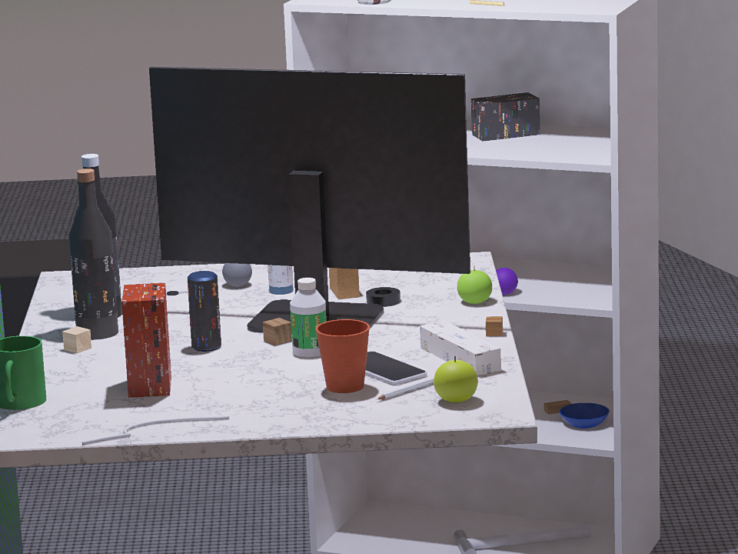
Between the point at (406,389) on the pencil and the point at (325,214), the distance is 46 cm.
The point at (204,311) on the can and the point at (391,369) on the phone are 36 cm apart.
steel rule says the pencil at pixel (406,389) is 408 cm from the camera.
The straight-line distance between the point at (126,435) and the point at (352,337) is 41 cm.
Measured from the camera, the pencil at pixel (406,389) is 408 cm away.
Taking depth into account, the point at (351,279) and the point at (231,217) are 27 cm apart.
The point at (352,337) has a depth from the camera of 406 cm.
